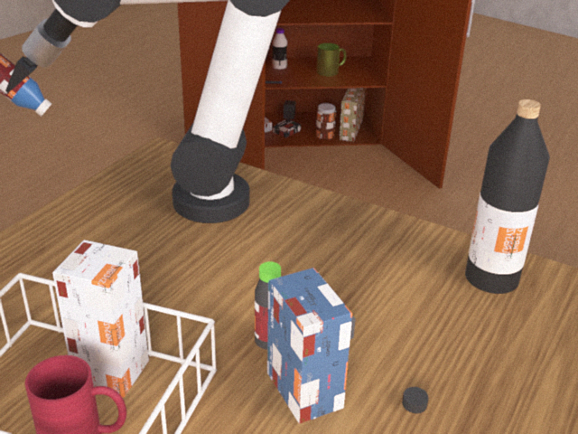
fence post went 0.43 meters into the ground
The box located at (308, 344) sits 0.887 meters from the camera.
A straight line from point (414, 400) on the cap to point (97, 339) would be 0.419 meters long.
